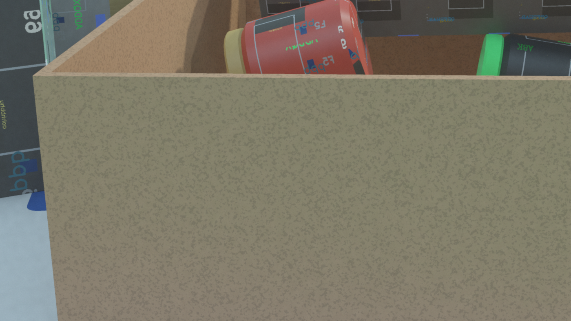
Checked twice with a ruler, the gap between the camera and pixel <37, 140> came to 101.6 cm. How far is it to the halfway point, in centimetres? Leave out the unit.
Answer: 50.8
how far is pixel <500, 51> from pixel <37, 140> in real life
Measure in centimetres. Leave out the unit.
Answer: 39
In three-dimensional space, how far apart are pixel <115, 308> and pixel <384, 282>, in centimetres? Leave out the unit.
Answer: 16.6
